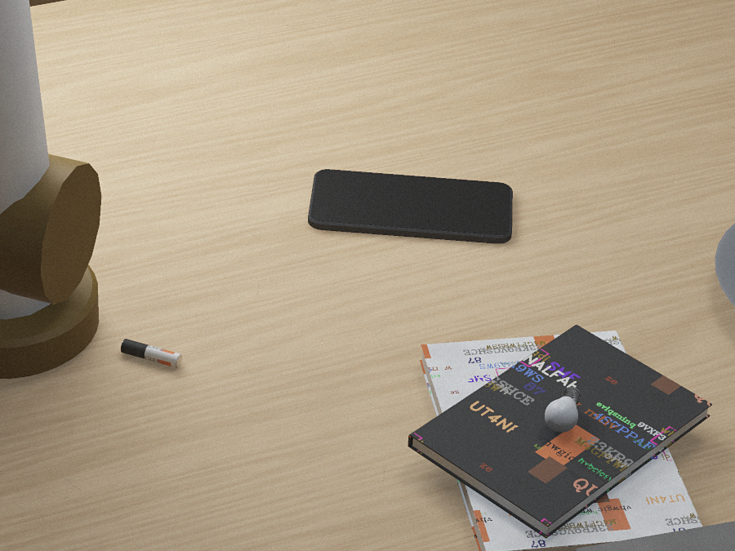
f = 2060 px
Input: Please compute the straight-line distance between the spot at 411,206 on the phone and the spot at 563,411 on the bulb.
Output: 0.31 m
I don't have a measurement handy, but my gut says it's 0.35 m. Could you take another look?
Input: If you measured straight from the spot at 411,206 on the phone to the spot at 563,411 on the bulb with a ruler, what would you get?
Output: 0.31 m
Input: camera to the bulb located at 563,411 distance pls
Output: 1.38 m
